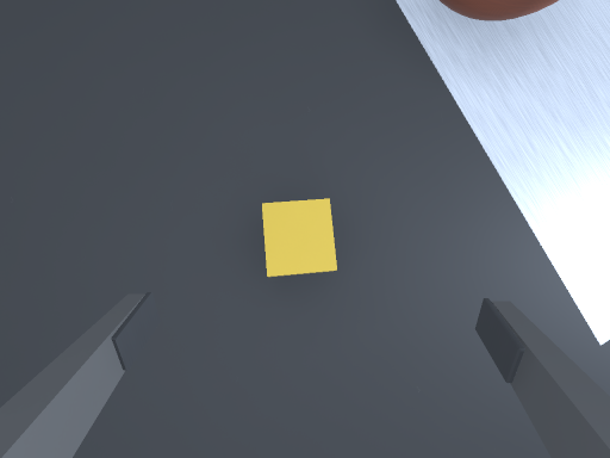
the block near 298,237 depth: 14.4 centimeters
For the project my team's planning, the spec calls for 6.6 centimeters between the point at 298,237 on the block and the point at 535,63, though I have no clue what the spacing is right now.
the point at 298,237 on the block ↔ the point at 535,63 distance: 17.5 centimeters
